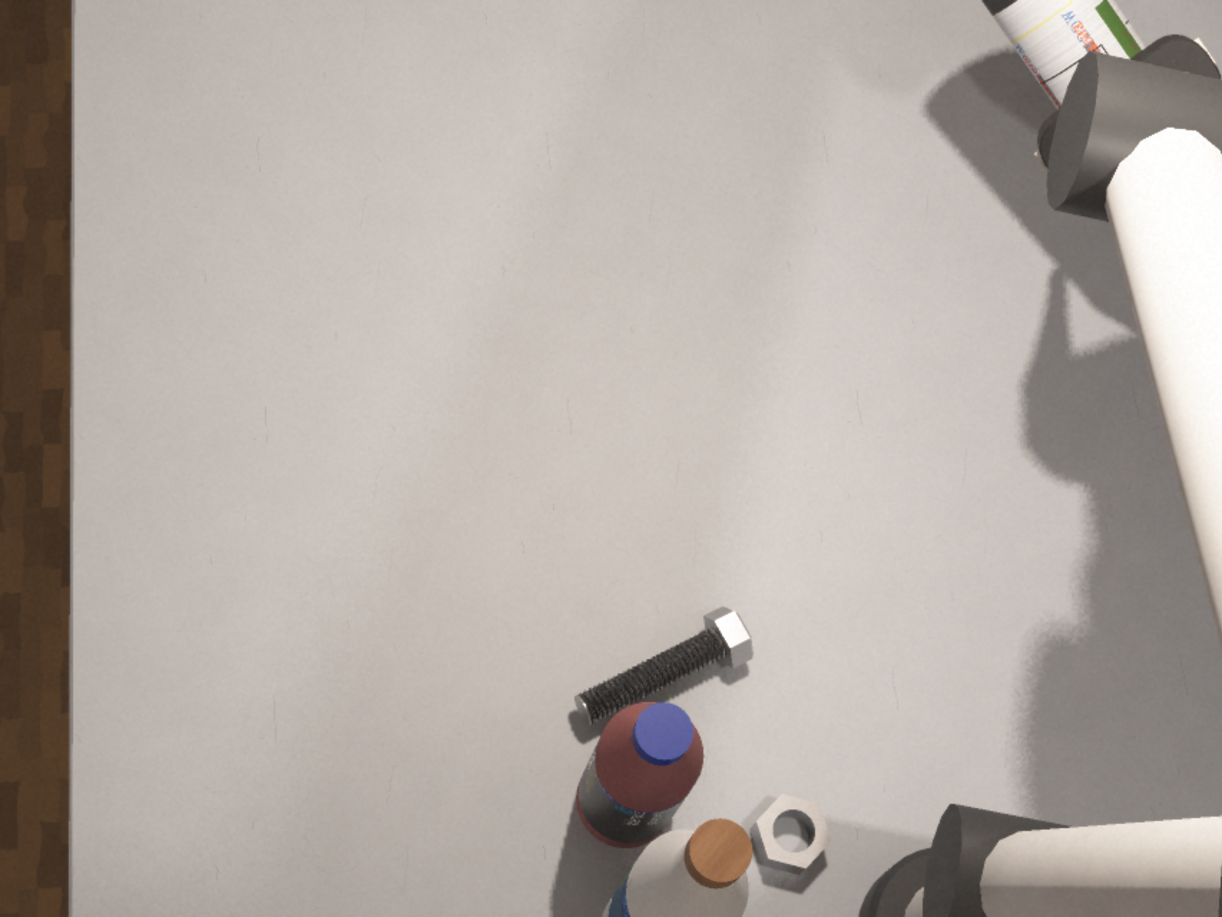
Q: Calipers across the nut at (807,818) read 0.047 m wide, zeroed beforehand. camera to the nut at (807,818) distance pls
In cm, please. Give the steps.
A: True size = 4.7 cm, as given
Endpoints: (762, 864), (818, 804)
Size in the image = √((818 - 762)² + (864 - 804)²) = 82 px
Focal length ≈ 2260 px
Depth = focal length × true size / size in the image = 2260 × 4.7 / 82 = 129.5 cm
